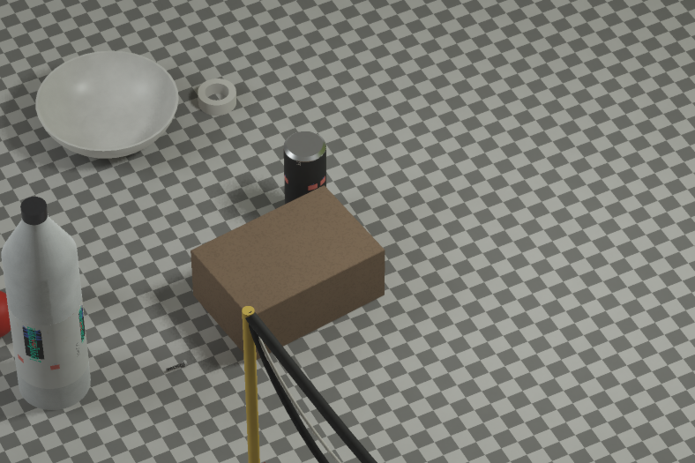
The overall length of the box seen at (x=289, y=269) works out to 0.22 m.
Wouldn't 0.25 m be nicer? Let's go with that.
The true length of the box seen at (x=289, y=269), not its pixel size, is 0.22 m.
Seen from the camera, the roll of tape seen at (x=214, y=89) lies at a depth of 3.83 m.
